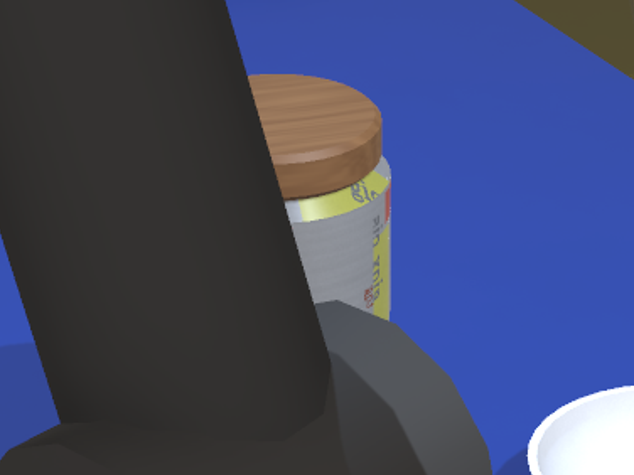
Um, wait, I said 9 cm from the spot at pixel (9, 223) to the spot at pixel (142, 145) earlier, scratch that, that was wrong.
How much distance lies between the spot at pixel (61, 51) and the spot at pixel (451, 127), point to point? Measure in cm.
~54 cm
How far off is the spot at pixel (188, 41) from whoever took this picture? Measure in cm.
~66 cm
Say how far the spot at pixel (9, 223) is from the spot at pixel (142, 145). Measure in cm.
~4 cm
